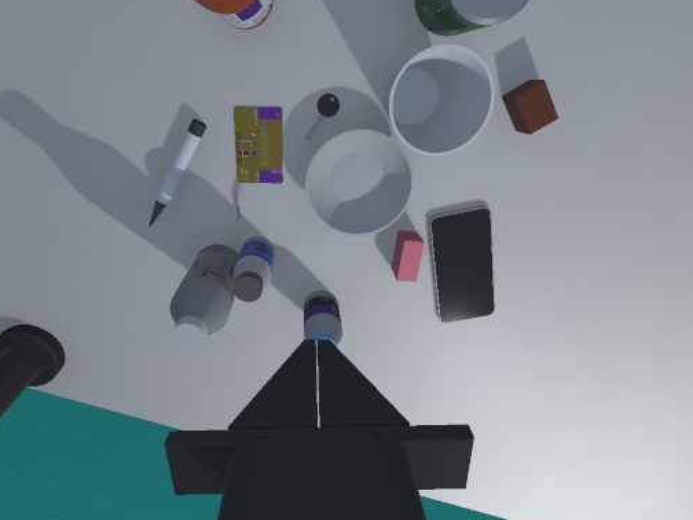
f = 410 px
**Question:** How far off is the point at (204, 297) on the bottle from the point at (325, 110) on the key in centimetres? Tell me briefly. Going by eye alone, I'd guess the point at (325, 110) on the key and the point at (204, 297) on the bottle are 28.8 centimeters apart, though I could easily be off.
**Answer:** ~23.9 centimeters

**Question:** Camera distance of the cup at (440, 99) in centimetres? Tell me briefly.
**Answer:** Approximately 45.2 centimeters.

